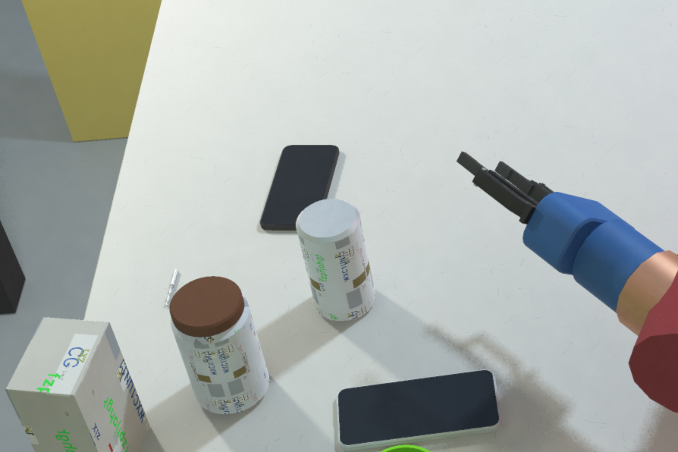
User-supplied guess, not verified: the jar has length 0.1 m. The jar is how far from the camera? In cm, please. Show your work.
Real span ≈ 14.2 cm
Opposite edges: (197, 278), (241, 410)
Span in pixels = √((241 - 197)² + (410 - 278)²) = 139 px
Focal length ≈ 1470 px
Distance from the camera = focal length × real span / span in pixels = 1470 × 14.2 / 139 = 150.2 cm
